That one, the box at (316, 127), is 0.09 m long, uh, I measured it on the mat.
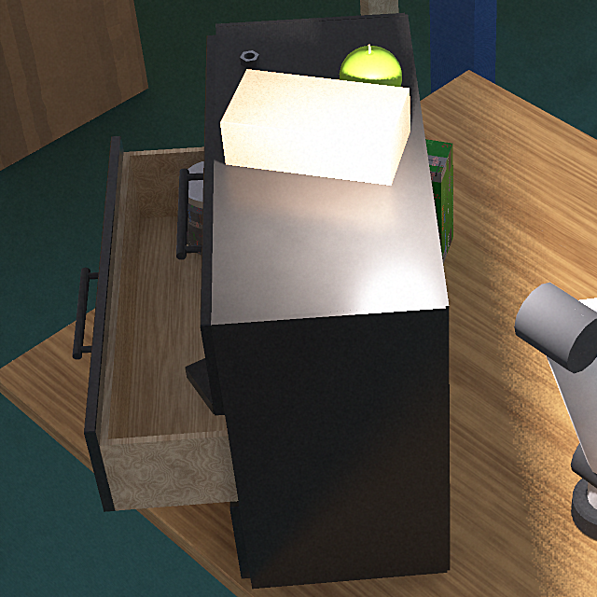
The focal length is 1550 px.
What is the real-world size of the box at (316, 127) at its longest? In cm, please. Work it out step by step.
Physical size ≈ 9.0 cm (as stated)
Answer: 9.0 cm
